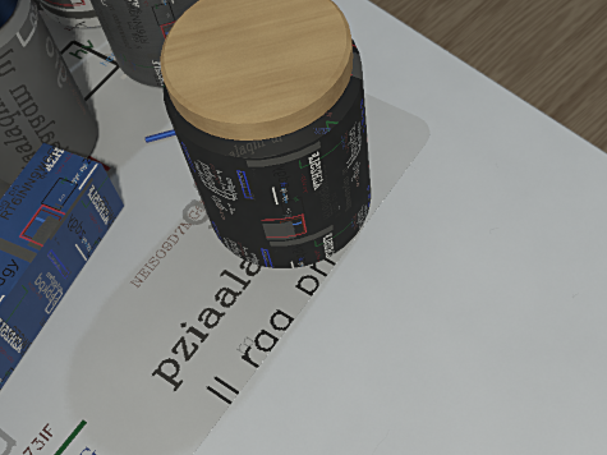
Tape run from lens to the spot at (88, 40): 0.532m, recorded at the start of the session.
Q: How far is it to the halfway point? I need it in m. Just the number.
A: 0.266
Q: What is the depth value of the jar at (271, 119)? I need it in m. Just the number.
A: 0.323
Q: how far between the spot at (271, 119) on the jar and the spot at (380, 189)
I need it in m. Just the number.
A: 0.135
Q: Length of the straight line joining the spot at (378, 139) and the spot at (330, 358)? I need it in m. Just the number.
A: 0.134
